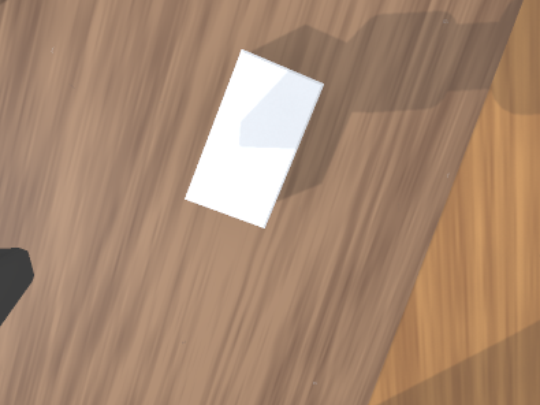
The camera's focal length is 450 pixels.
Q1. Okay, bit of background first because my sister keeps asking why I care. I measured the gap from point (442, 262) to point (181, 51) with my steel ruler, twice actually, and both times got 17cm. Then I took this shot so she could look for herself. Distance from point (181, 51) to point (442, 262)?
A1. 17cm

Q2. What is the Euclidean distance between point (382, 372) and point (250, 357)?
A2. 7.3cm

